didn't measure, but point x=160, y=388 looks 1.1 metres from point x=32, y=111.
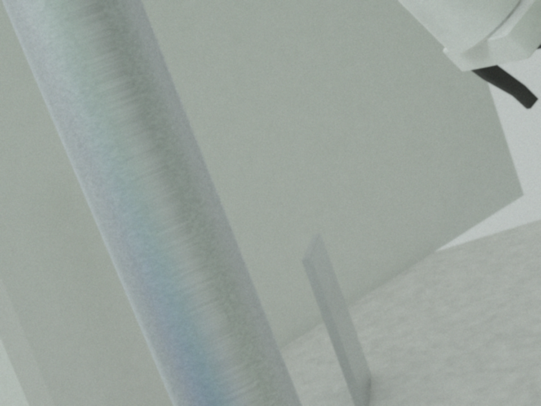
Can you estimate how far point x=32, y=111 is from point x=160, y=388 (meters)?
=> 1.284 metres
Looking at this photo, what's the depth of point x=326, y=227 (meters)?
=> 4.183 metres
